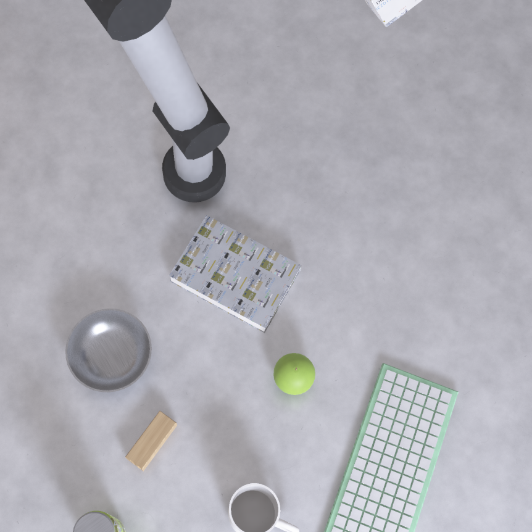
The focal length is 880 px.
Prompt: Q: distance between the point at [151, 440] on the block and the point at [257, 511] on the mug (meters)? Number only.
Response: 0.2

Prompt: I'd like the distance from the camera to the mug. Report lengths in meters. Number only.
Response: 1.37

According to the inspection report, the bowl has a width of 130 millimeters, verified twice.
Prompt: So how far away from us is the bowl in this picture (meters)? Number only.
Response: 1.36

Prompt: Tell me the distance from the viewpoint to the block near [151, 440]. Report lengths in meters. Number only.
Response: 1.29

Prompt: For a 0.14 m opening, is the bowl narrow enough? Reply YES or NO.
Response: YES

